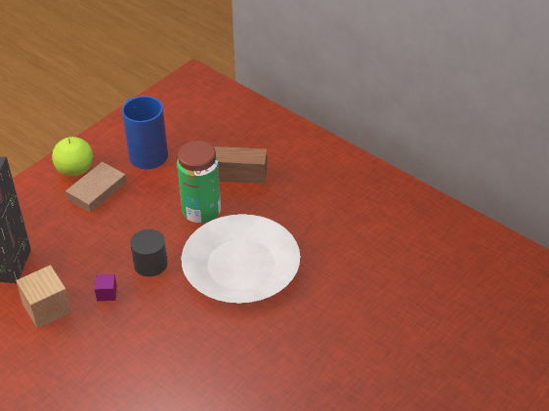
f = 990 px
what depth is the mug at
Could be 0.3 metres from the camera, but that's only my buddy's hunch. 1.64 metres
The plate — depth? 1.53 metres
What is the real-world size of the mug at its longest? 0.12 metres
